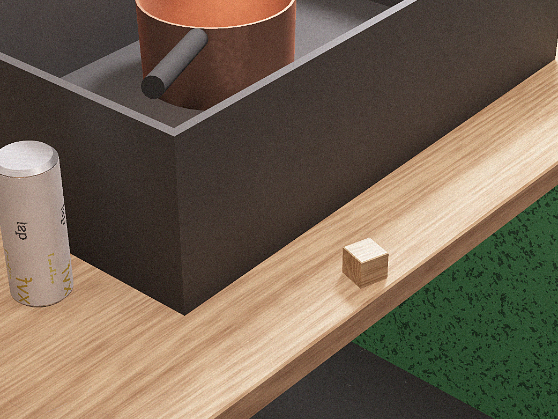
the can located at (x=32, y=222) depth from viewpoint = 101 cm
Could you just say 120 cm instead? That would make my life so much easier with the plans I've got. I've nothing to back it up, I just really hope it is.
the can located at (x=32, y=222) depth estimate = 101 cm
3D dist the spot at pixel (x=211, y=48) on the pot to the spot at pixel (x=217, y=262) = 31 cm
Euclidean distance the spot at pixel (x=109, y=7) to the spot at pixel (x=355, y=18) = 30 cm
